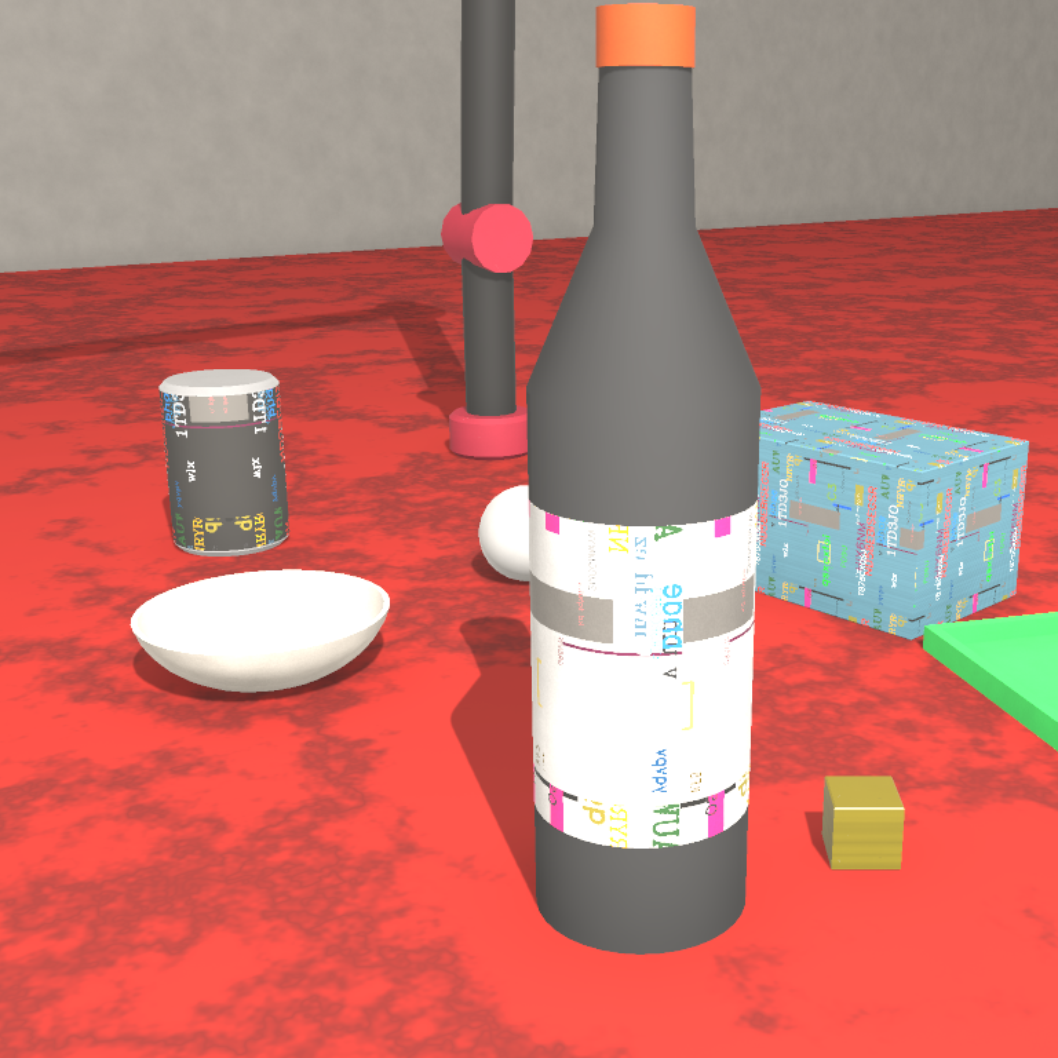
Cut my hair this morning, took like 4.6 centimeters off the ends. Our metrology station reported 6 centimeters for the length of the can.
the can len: 6 centimeters.
